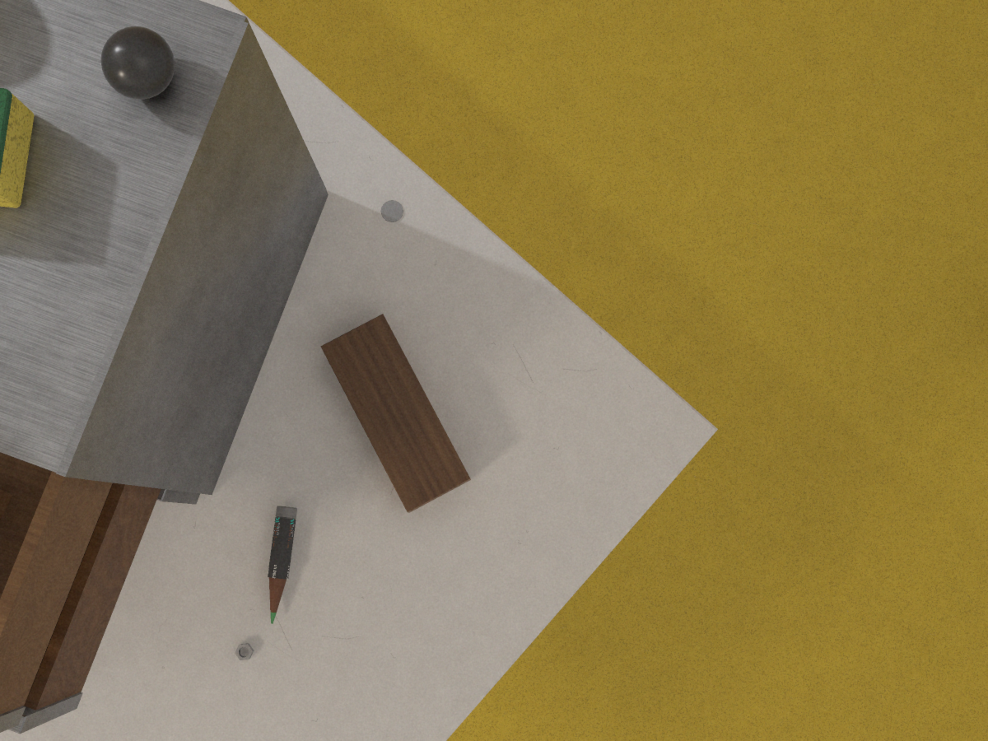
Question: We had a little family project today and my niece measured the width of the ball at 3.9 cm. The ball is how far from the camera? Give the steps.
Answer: Physical size = 3.9 cm (as stated)
Edge pixels: (111, 36), (164, 88)
Size in the image = sqrt((164 - 111)**2 + (88 - 36)**2) = 74 px
Focal length ~ 1240 px
Distance = focal length * physical size / size in the image = 1240 * 3.9 / 74 = 65.4 cm
